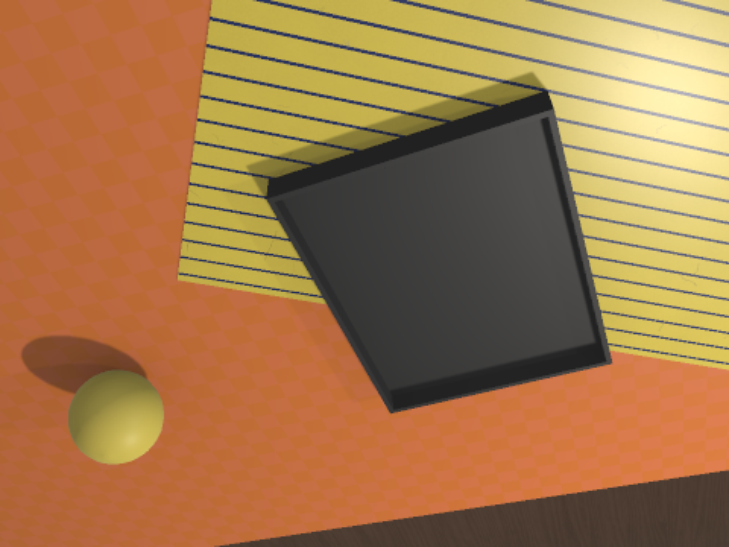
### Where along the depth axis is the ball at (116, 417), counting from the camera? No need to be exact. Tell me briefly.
The ball at (116, 417) is at a depth of 31 centimetres.

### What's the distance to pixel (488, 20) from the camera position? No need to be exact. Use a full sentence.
Seen from the camera, pixel (488, 20) lies at a depth of 23 centimetres.

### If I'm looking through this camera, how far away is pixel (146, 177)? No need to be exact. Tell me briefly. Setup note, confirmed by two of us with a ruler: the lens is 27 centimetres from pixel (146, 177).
The camera depth at pixel (146, 177) is 27 centimetres.

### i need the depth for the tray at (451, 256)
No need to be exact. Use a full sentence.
In camera coordinates, the tray at (451, 256) has a depth of 29 centimetres.

